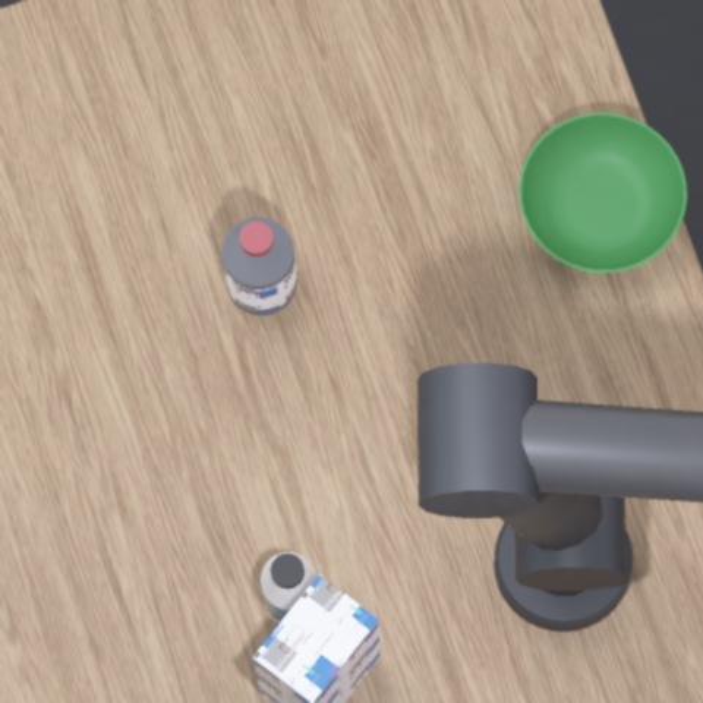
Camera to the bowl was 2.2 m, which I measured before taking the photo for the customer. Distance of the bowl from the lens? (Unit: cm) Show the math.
Depth ≈ 220.0 cm, as given
Answer: 220.0 cm
